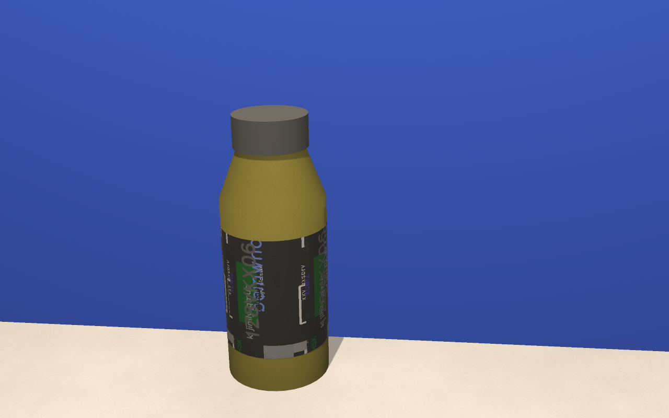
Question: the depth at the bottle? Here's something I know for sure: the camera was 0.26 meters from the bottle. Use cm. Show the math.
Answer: Distance = 26.0 cm (as stated)
Answer: 26.0 cm
